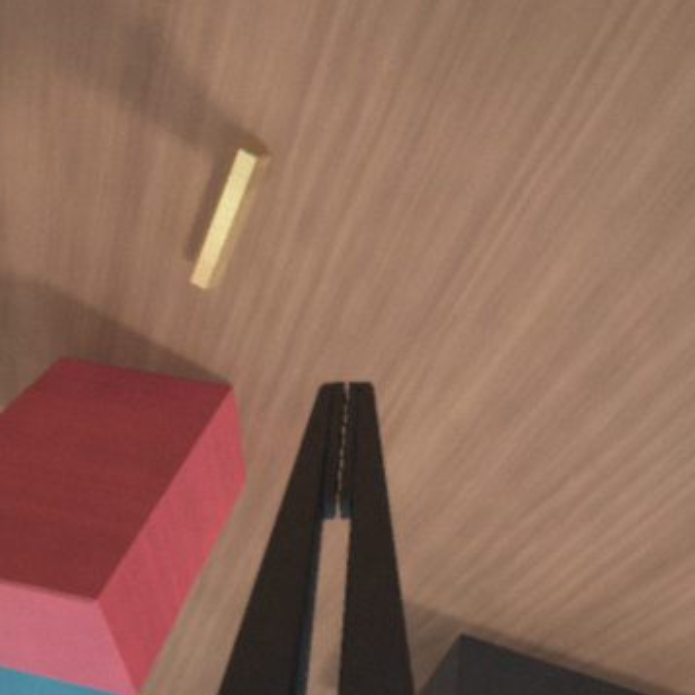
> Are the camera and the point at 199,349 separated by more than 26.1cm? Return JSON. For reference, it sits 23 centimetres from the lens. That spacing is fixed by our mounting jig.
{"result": false}
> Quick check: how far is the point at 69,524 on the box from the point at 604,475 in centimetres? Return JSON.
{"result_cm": 18.3}
